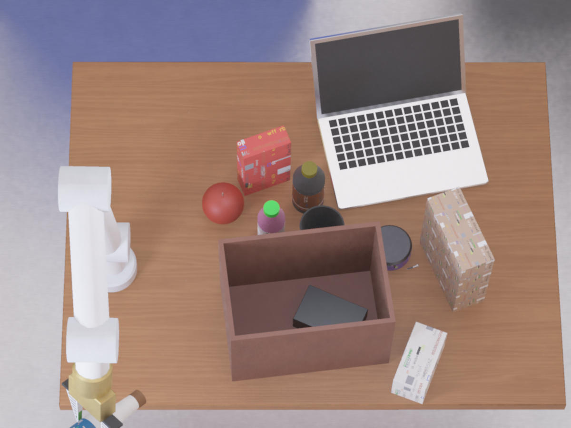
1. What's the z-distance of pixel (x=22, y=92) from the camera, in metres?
around 5.32 metres
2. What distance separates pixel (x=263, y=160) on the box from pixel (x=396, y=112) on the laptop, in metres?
around 0.33 metres
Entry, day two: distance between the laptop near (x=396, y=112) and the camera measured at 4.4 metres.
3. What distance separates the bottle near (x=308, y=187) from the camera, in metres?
around 4.22 metres
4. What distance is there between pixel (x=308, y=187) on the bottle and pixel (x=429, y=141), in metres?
around 0.31 metres
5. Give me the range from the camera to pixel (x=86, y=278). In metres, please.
around 3.61 metres
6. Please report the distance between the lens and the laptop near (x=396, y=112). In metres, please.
4.4 metres
